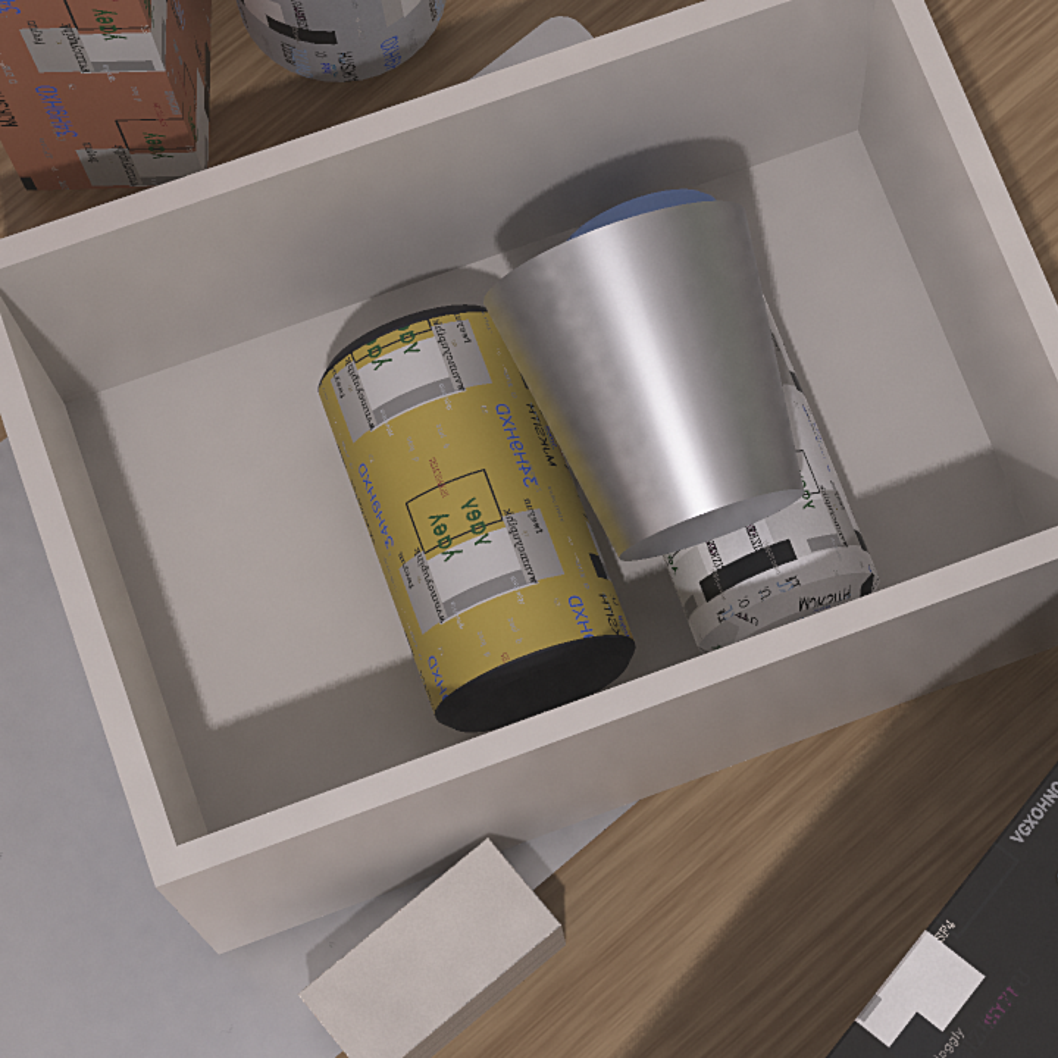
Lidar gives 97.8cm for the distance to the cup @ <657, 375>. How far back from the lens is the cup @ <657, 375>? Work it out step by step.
Depth: about 97.8 cm (given)
No estimate is needed, so the answer is 97.8 cm.
